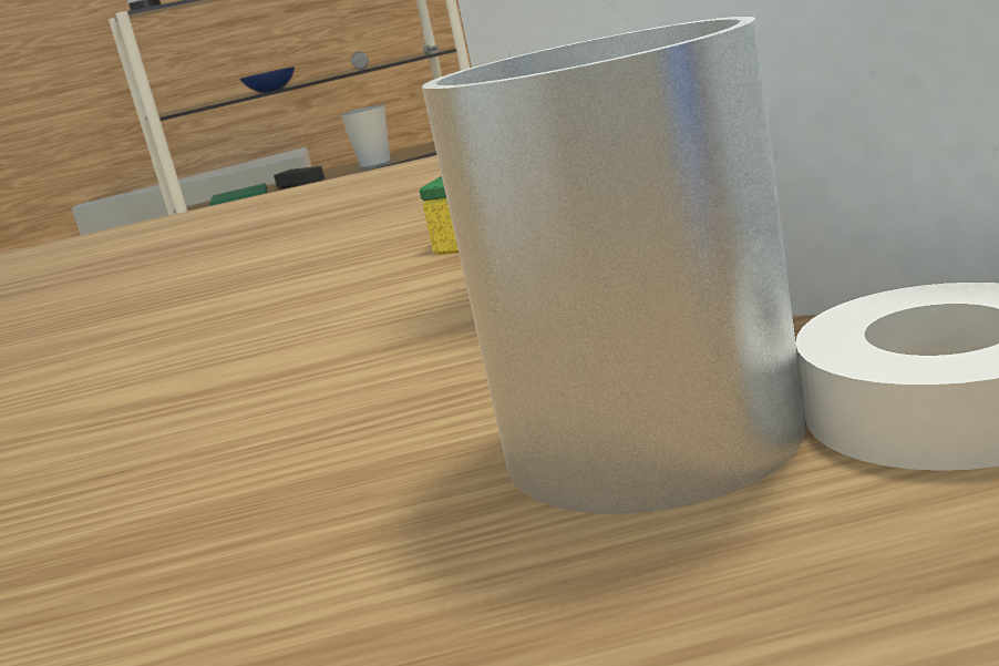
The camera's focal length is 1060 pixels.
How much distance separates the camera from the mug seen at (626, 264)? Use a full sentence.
The range from the camera to the mug seen at (626, 264) is 0.205 meters.

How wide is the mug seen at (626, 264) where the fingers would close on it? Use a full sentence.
The width across the mug seen at (626, 264) works out to 0.067 meters.

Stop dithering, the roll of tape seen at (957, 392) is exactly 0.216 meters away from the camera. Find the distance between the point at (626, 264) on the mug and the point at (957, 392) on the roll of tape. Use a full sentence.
As the crow flies, the point at (626, 264) on the mug to the point at (957, 392) on the roll of tape is 0.073 meters.

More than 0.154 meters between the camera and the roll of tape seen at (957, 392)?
yes

